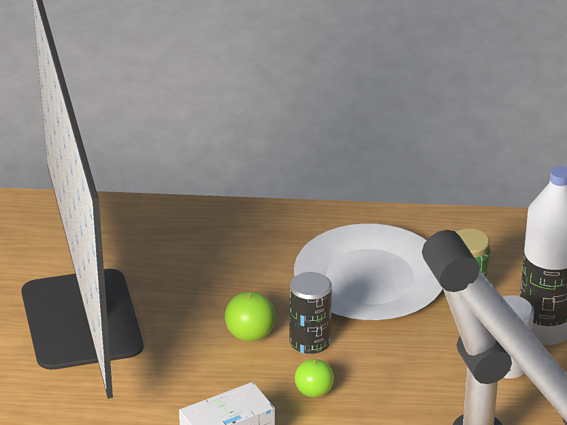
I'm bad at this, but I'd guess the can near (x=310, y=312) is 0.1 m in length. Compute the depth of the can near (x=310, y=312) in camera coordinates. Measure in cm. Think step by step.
Real size ≈ 13.3 cm
Endpoints: (310, 272), (310, 354)
Apparent size = 354 - 272 = 82 px
Focal length ≈ 2120 px
Distance from the camera = focal length × real size / apparent size = 2120 × 13.3 / 82 = 343.9 cm
